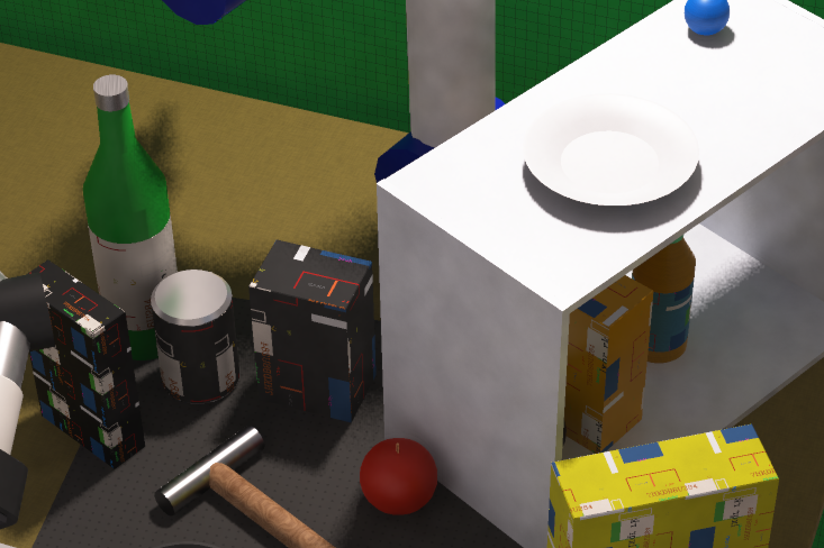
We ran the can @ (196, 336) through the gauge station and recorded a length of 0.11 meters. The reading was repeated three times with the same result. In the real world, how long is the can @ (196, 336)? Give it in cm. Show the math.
True size = 11.0 cm, as given
Answer: 11.0 cm
